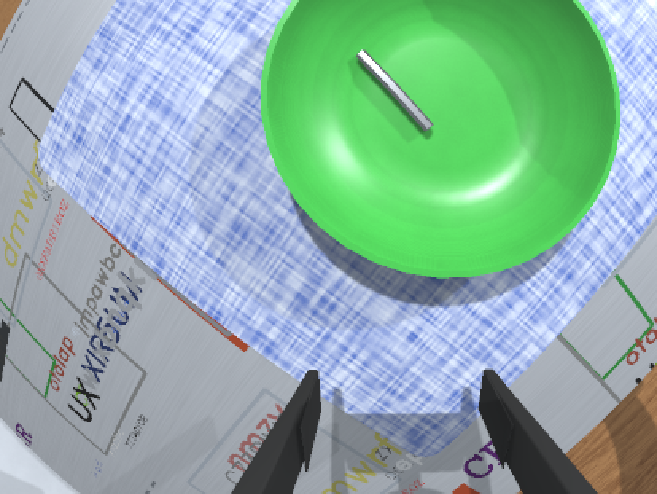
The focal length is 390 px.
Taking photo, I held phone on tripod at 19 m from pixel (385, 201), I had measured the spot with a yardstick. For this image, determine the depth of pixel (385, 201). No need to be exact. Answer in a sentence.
About 19 cm, going by the photo. Is 19 m a typo?
